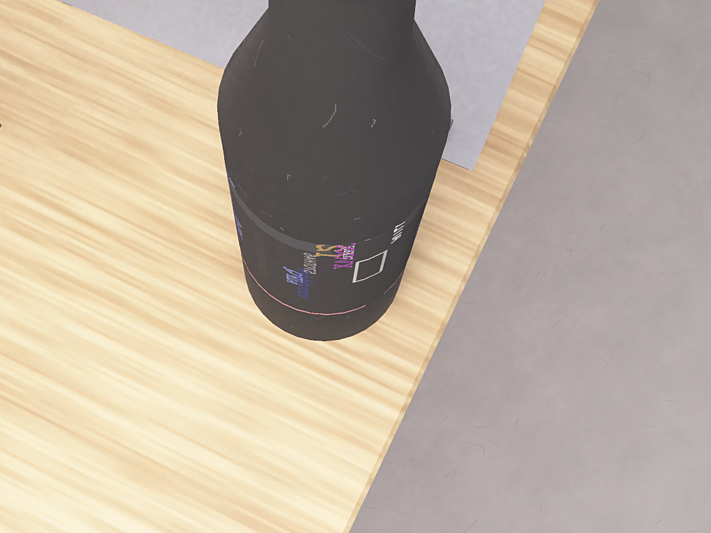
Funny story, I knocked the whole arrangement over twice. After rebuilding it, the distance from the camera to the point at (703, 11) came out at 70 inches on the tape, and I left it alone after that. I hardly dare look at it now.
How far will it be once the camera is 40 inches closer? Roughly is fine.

30 inches.

